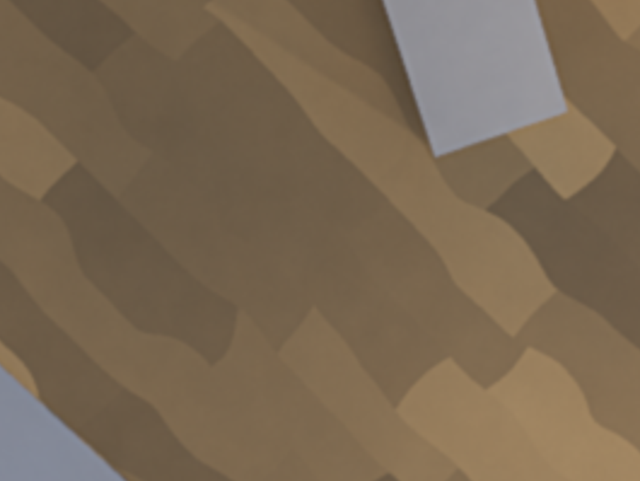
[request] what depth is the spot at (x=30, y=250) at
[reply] 28.7 centimeters
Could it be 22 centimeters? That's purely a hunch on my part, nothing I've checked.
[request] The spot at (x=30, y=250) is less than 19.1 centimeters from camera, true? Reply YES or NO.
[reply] NO
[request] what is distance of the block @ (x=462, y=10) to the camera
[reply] 21.8 centimeters
